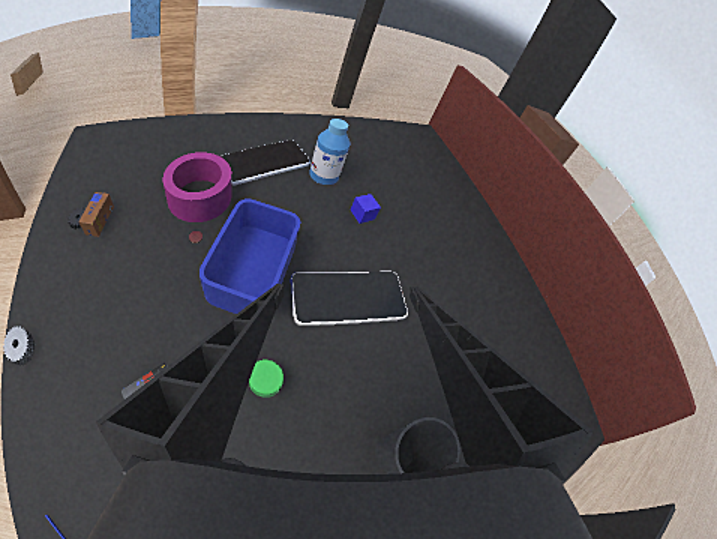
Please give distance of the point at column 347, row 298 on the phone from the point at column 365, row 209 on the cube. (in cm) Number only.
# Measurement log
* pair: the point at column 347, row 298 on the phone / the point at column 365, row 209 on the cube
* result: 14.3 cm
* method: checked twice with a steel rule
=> 14.3
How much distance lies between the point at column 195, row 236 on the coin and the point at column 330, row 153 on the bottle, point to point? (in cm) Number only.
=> 23.5
